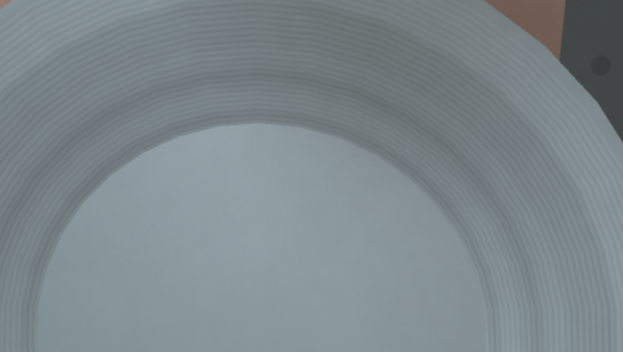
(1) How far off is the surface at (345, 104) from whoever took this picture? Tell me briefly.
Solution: The camera is 18.5 centimetres from the surface at (345, 104).
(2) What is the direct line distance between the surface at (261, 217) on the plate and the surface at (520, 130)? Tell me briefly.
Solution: It's about 7.2 centimetres.
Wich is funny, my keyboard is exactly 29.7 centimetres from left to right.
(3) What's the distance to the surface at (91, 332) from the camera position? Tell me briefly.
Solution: About 20.4 centimetres.
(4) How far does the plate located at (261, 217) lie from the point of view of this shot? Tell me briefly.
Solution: 19.6 centimetres.
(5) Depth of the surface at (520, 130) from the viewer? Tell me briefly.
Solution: 17.8 centimetres or so.
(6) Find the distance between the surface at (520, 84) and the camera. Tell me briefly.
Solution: Somewhere near 17.3 centimetres.
